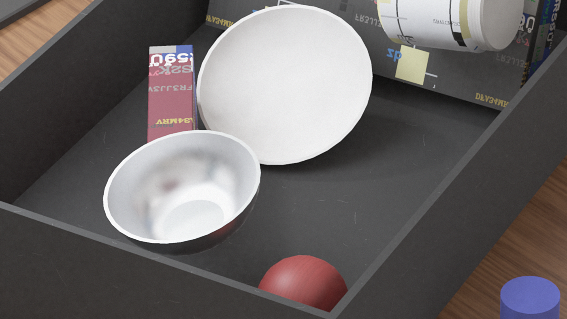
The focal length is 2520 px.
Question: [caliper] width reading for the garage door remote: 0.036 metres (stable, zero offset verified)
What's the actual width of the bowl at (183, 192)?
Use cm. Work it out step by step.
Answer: Distance from the camera ≈ 200.8 cm
Edge pixels: (109, 220), (259, 167)
Size in the image = √((259 − 109)² + (220 − 167)²) = 159 px
Physical size = distance from the camera × size in the image ÷ focal length = 200.8 × 159 ÷ 2520 = 12.7 cm
